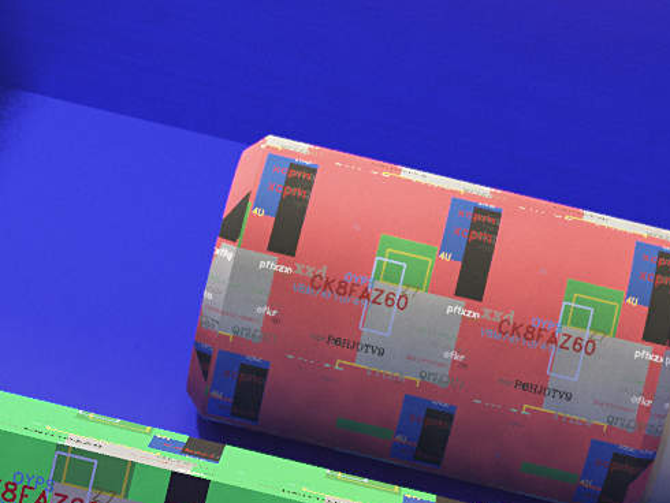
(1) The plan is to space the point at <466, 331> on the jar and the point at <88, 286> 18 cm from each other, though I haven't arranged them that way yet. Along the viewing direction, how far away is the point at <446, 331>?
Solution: 98.4 cm
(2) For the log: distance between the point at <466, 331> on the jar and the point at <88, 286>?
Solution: 16.3 cm
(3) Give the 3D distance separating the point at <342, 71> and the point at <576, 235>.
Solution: 24.4 cm
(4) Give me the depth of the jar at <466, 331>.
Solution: 98.4 cm
